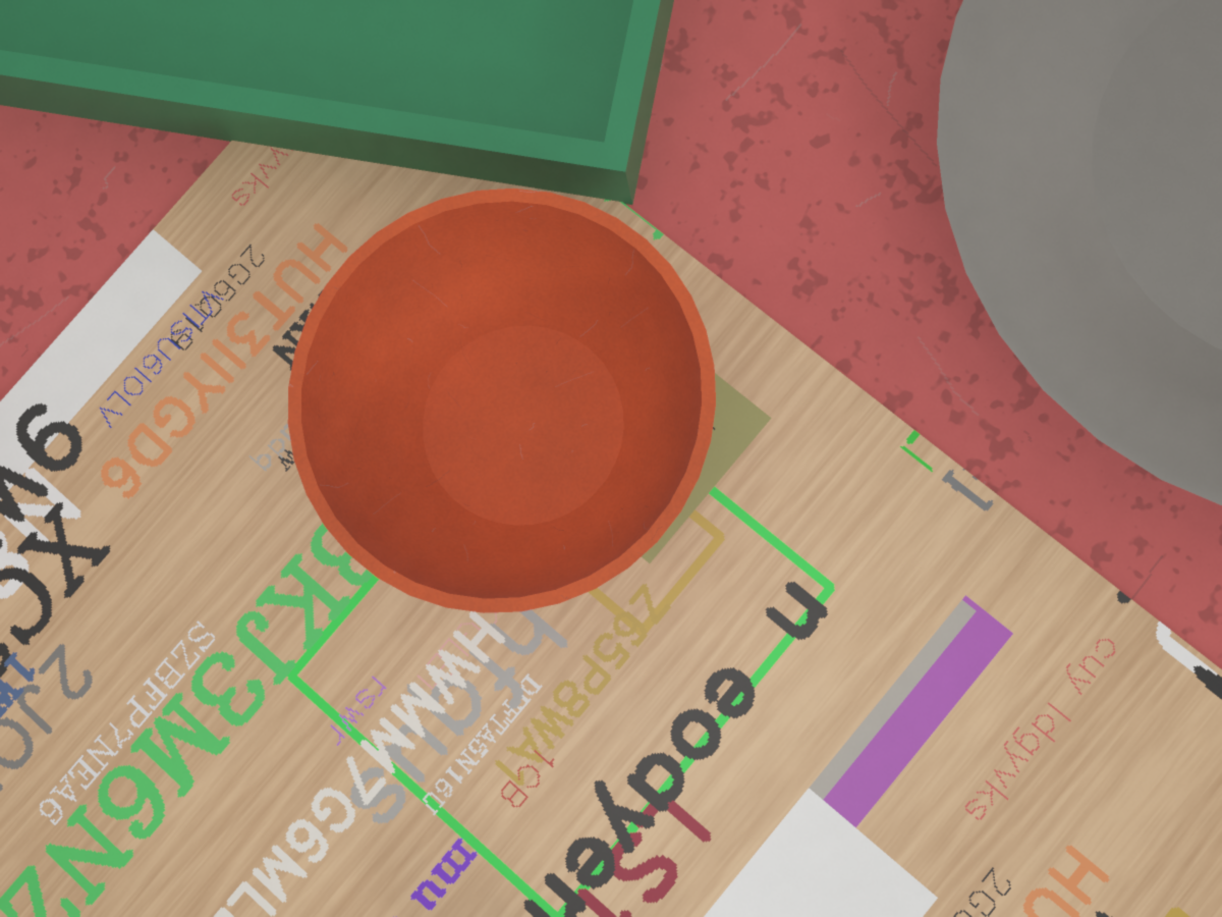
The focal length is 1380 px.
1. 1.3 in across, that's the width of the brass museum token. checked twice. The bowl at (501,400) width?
Approximately 3.6 in
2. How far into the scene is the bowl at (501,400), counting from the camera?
Approximately 12.9 in
